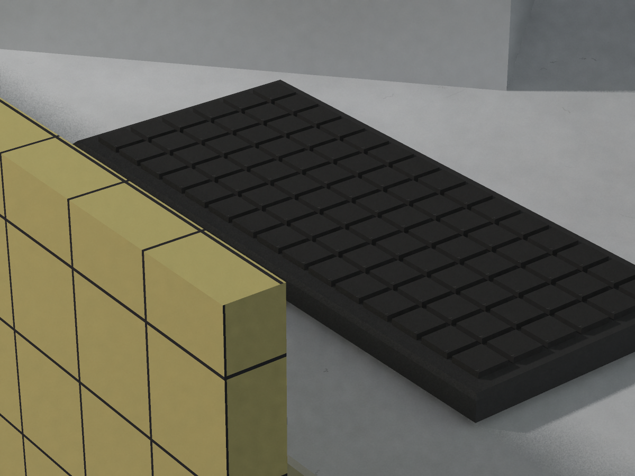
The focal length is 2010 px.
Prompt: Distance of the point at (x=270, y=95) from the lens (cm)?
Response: I'd say 104.2 cm.

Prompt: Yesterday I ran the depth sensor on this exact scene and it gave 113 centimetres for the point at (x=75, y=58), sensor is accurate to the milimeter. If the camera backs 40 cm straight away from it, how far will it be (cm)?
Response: That would be 153 cm.

